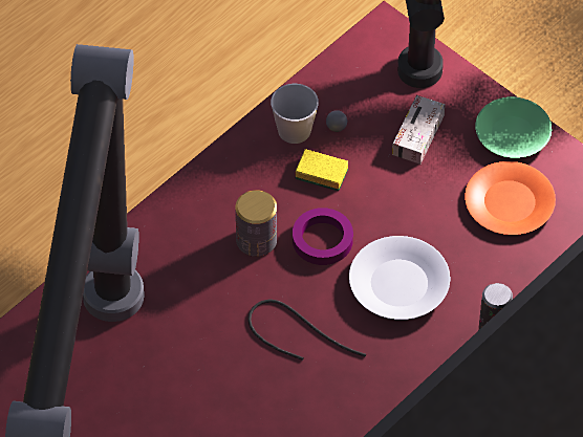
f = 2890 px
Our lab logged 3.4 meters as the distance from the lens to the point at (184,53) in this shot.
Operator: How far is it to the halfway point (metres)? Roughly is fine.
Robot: 1.7 meters.
